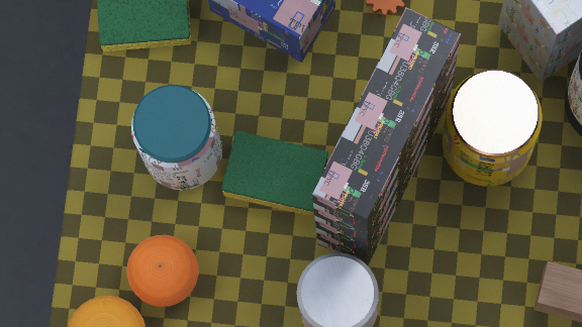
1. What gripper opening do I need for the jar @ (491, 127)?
About 8 centimetres.
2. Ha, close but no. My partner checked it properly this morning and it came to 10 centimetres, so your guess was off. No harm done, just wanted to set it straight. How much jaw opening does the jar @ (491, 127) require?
10 centimetres.
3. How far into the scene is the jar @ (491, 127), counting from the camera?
About 250 centimetres.
